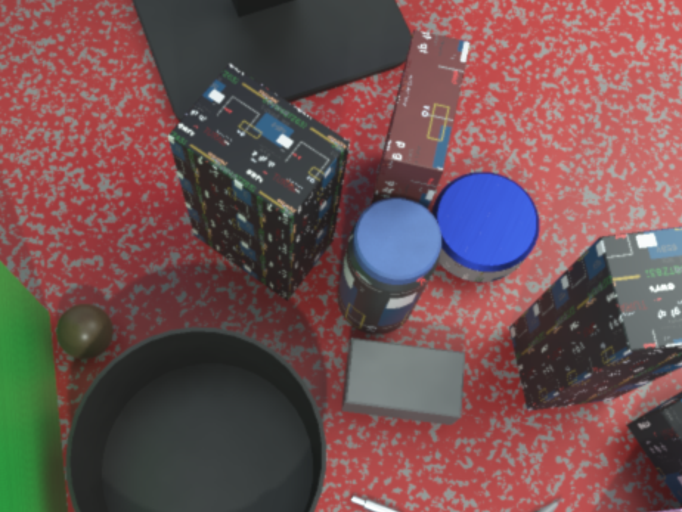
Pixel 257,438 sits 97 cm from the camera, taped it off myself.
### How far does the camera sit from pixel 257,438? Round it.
Depth: 97 cm.

